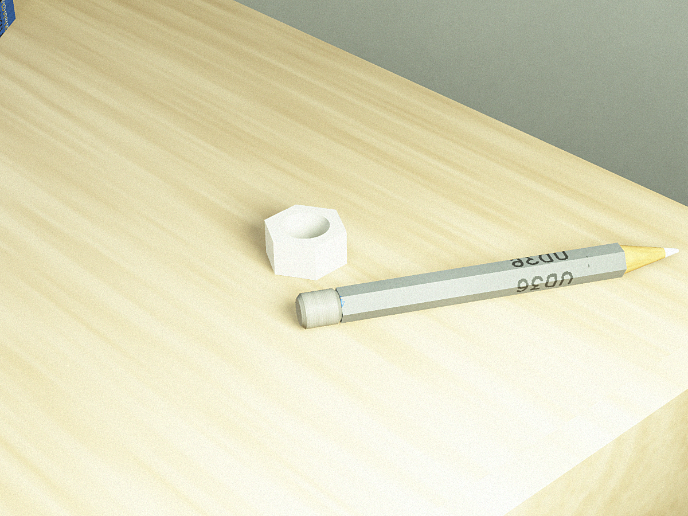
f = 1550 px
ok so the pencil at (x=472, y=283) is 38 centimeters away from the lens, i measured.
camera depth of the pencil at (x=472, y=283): 38 centimeters
